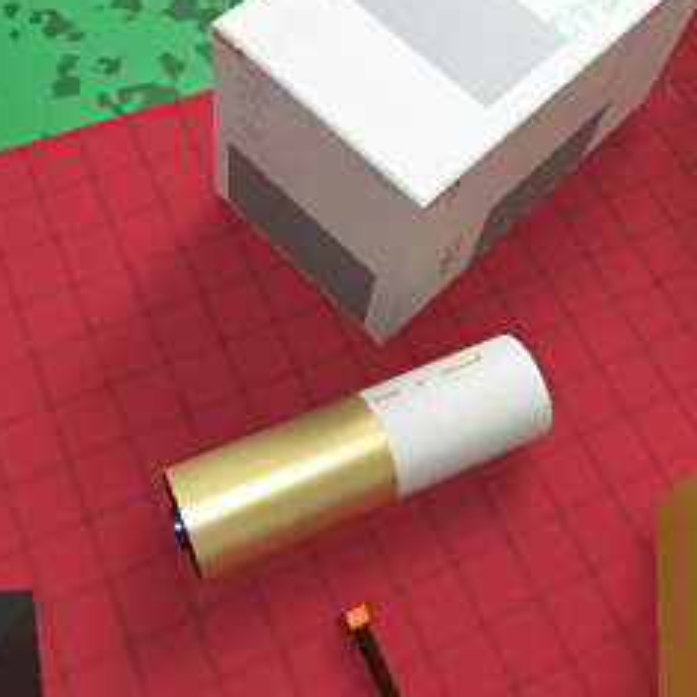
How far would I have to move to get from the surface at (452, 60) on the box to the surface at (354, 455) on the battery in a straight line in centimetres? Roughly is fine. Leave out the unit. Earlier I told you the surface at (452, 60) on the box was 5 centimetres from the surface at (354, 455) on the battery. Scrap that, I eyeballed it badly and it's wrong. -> 7
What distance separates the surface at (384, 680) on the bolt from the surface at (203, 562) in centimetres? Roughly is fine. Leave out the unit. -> 4
